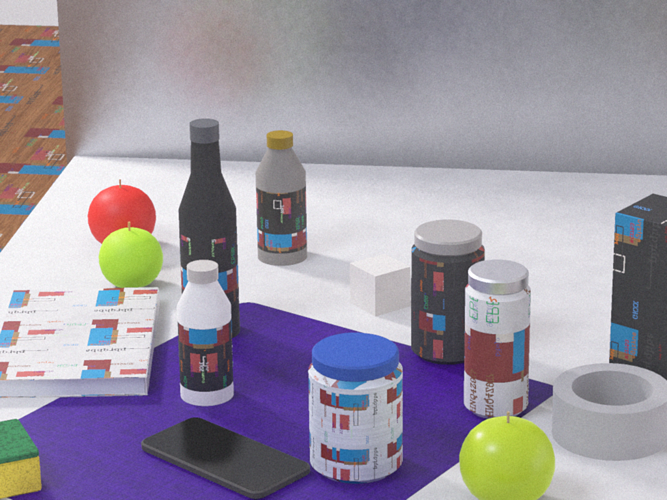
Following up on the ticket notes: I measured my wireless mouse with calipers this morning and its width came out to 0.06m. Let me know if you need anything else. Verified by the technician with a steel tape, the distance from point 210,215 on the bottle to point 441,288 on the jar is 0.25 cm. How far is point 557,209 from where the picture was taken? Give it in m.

2.51m.

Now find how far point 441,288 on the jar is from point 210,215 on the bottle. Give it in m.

About 0.25m, going by the photo. Is 0.25 cm a typo?

